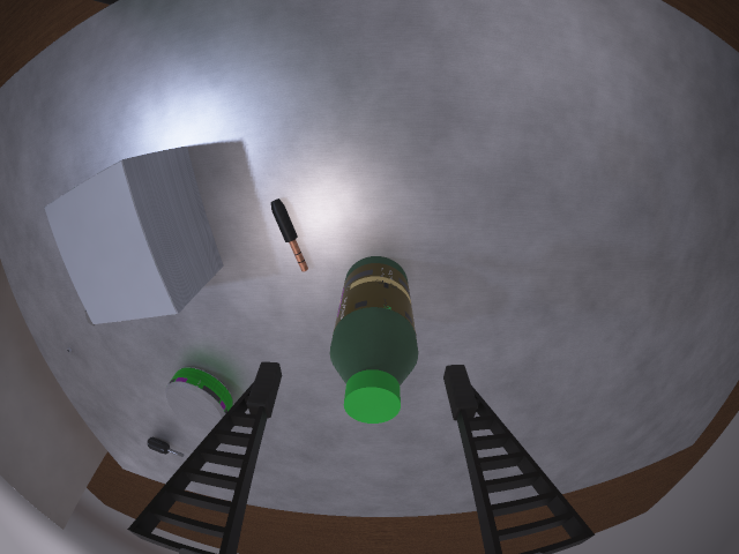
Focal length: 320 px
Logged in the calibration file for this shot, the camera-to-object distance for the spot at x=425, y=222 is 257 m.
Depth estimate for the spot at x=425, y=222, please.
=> Roughly 257 mm. The 257 m figure must have the wrong number or unit.
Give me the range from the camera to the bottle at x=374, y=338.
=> 179 mm.
